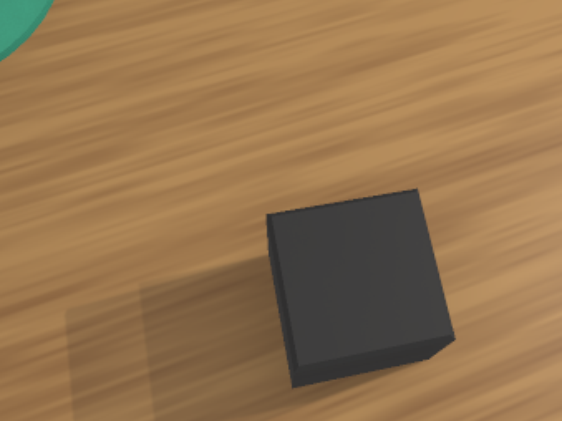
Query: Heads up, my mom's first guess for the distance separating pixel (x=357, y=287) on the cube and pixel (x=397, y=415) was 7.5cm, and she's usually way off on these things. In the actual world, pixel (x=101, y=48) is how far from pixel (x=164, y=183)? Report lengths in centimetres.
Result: 5.6cm
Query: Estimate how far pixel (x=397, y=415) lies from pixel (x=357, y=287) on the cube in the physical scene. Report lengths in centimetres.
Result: 5.5cm
